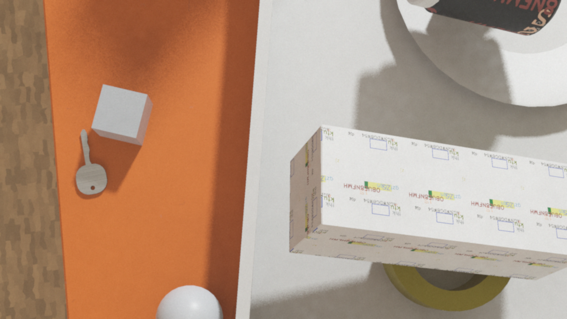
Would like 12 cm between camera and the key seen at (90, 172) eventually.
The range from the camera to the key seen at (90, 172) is 73.5 cm.
